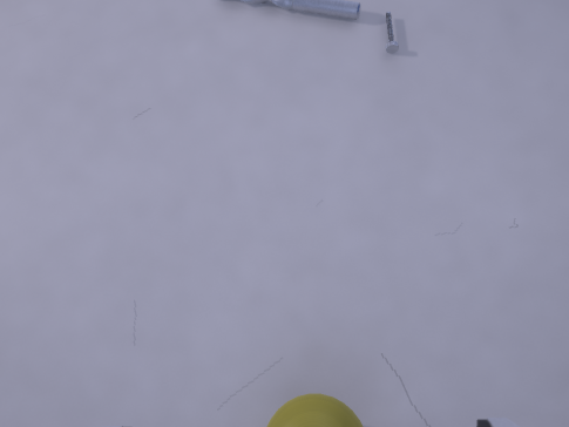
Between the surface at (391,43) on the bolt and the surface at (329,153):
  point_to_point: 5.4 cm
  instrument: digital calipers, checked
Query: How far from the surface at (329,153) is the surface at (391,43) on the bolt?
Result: 5.4 cm
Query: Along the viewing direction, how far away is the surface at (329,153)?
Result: roughly 19.1 cm
